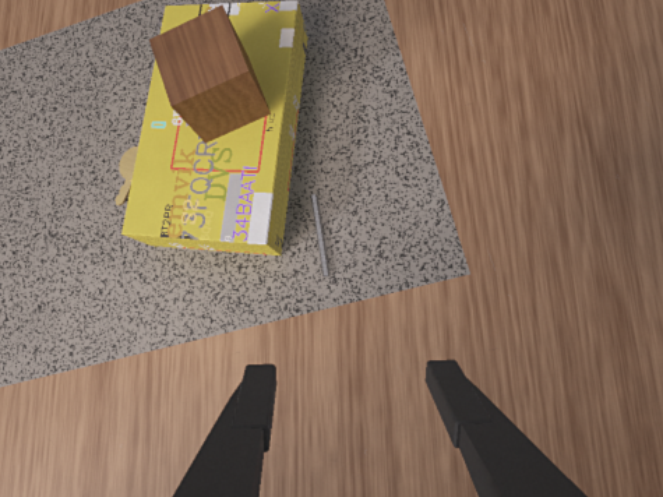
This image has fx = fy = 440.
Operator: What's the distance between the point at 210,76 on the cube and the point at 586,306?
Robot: roughly 254 mm
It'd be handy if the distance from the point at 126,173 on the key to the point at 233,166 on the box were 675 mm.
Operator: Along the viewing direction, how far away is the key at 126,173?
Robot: roughly 323 mm
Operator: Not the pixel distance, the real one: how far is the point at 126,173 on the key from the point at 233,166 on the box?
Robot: roughly 105 mm
